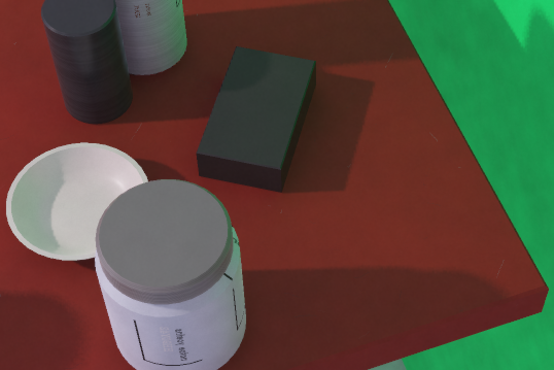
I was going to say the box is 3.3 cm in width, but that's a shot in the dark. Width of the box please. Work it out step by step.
Depth ~ 72.0 cm
Edge pixels: (214, 104), (300, 132)
Size in the image = sqrt((300 - 214)**2 + (132 - 104)**2) = 90 px
Focal length ~ 1200 px
Physical size = depth * size in the image / focal length = 72.0 * 90 / 1200 = 5.4 cm
